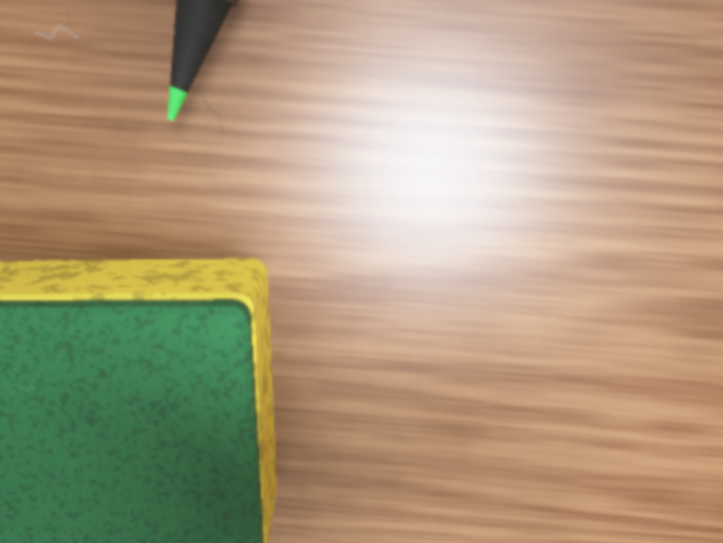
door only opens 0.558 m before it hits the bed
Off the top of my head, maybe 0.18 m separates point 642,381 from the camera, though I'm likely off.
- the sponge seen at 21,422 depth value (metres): 0.102
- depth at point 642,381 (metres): 0.141
